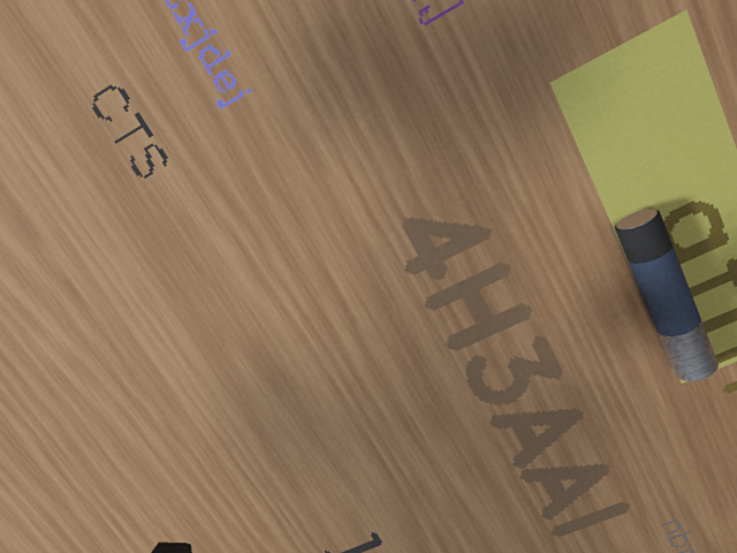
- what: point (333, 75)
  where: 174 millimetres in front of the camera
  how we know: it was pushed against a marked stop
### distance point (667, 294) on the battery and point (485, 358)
59 millimetres.

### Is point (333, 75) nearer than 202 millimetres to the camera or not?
Yes.

